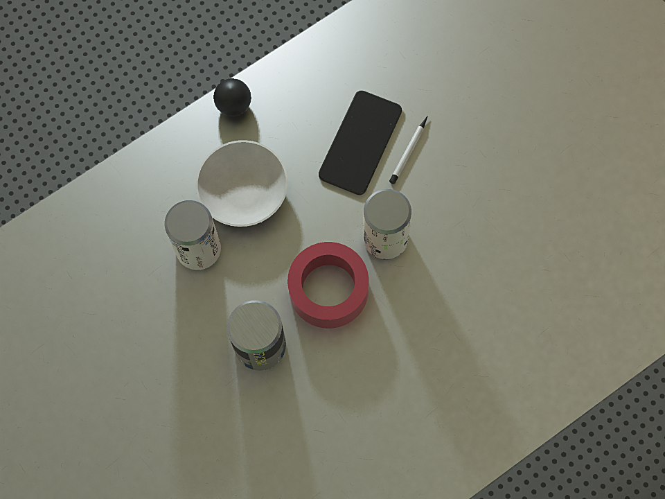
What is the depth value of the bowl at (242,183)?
187 centimeters

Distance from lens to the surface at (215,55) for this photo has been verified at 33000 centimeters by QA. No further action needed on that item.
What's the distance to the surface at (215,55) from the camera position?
That 33000 centimeters doesn't fit this picture. I'd estimate 293 centimeters.

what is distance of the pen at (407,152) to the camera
187 centimeters

